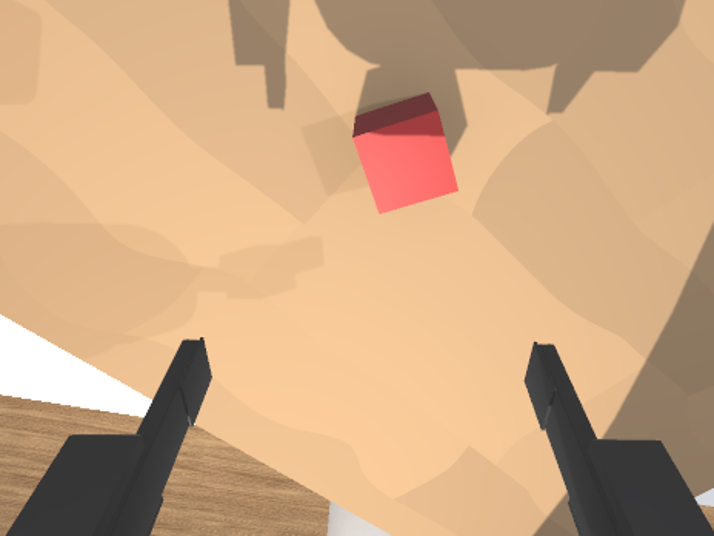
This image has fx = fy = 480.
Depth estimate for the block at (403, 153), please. 17.5 centimeters
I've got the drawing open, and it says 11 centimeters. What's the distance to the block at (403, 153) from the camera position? 11 centimeters
